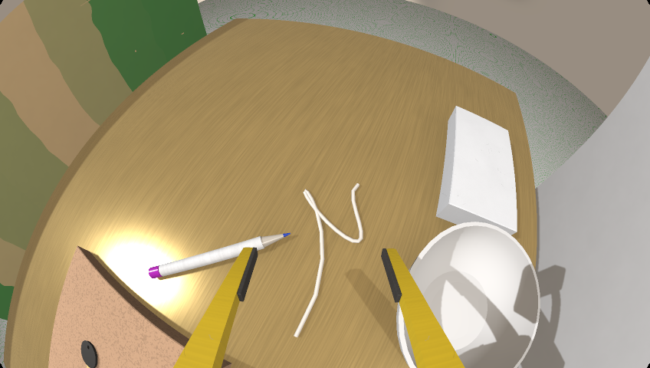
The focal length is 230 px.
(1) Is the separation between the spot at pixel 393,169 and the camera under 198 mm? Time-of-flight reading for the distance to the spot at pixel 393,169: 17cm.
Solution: yes
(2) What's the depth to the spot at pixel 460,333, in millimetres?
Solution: 105 mm
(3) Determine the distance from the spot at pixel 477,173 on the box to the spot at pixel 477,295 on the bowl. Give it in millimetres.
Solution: 86 mm
